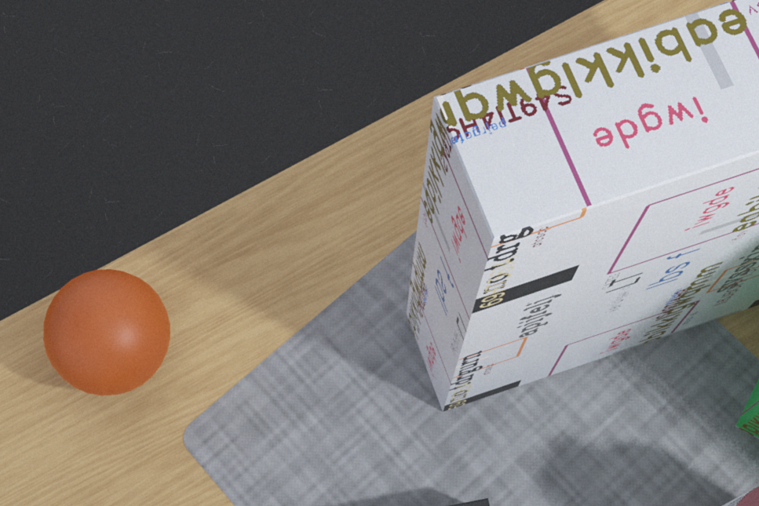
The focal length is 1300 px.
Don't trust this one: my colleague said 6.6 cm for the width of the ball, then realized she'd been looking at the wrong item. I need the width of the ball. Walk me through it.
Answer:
Distance from the camera ≈ 67.1 cm
Edge pixels: (43, 332), (169, 332)
Apparent size = 169 − 43 = 126 px
True size = distance from the camera × apparent size / focal length = 67.1 × 126 / 1300 = 6.5 cm
